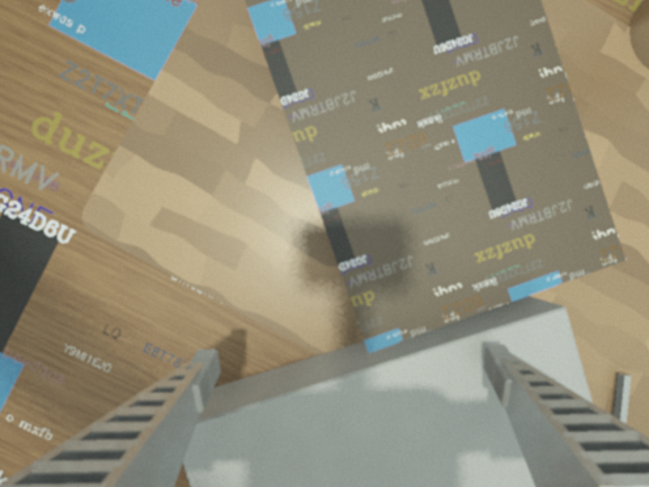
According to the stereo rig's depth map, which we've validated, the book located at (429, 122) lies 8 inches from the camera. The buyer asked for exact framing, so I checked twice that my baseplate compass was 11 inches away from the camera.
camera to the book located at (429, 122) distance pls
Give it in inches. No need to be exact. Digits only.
8
